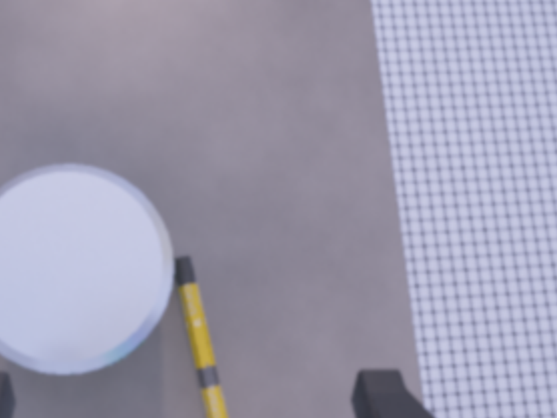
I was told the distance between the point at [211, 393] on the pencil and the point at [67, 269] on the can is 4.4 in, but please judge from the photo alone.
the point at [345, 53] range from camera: 14.9 in
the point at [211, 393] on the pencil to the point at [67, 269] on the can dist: 5 in
